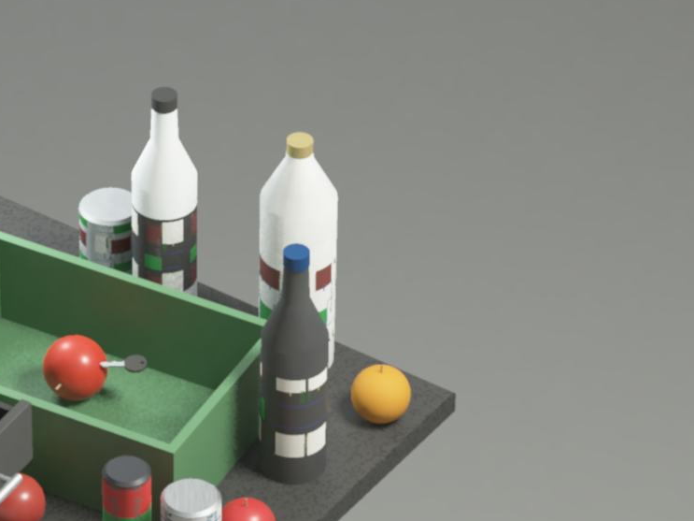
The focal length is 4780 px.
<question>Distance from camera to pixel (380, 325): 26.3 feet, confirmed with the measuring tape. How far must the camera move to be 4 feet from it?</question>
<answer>22.3 feet</answer>
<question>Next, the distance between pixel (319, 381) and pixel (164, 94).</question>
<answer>1.5 feet</answer>
